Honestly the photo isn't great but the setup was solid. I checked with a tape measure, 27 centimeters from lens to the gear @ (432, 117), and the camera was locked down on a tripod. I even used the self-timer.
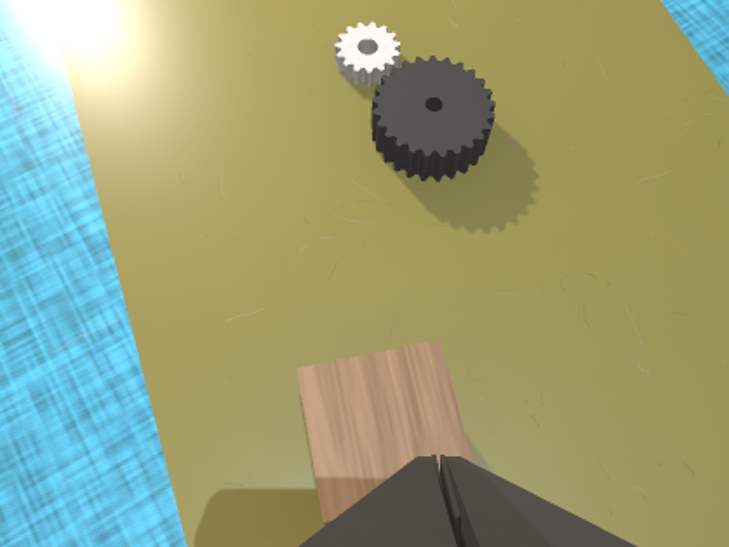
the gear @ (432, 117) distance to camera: 27 centimeters
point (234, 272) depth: 26 centimeters
